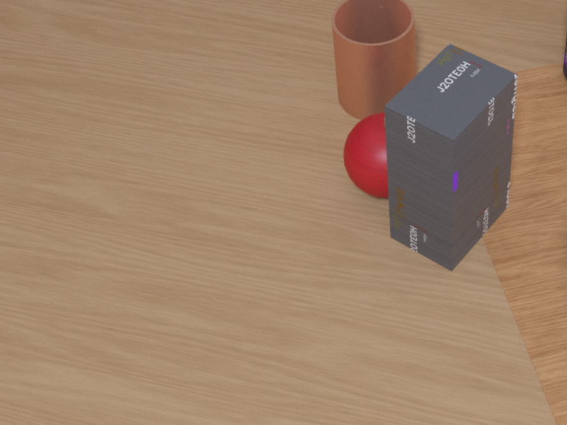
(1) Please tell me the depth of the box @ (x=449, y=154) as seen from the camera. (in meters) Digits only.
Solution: 0.887
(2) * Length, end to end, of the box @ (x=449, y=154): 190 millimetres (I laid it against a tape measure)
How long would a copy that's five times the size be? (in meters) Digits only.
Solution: 0.95
